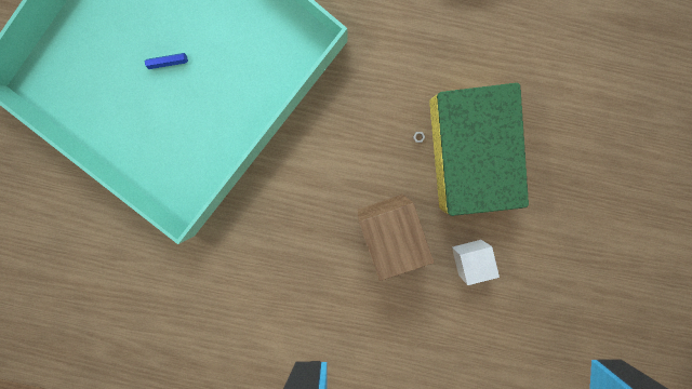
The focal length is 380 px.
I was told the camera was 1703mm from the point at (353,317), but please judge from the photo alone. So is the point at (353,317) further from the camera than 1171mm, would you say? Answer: No.
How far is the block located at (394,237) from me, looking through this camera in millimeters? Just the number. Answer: 305
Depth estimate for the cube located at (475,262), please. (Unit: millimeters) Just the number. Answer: 348
